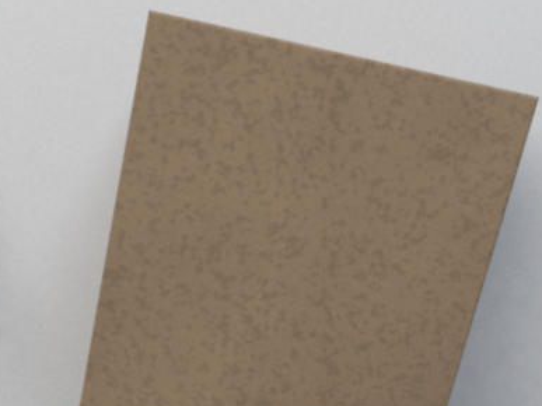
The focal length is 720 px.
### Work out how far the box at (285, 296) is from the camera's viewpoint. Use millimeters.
185 millimetres

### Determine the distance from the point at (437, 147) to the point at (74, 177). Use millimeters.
130 millimetres

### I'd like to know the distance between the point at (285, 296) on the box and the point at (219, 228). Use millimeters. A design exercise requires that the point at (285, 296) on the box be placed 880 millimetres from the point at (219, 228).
25 millimetres

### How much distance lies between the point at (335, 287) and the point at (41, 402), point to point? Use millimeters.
139 millimetres

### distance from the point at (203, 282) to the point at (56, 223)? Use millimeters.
91 millimetres

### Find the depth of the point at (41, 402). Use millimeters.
263 millimetres

